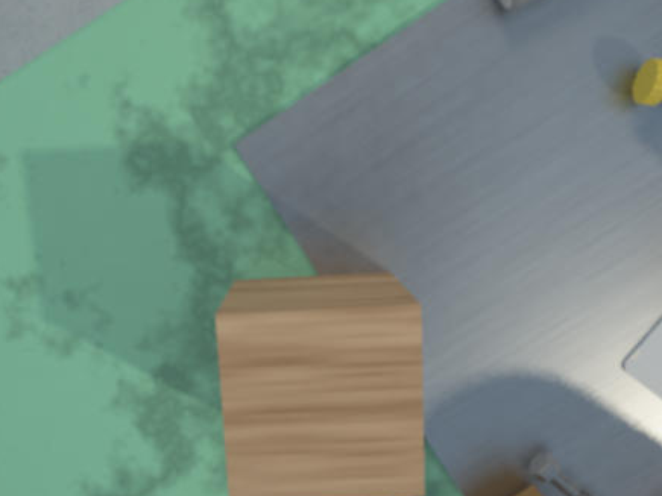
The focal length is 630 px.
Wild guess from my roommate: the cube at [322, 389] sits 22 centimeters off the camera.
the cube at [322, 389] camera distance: 18 centimeters.
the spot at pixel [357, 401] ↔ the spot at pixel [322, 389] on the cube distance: 1 centimeter.
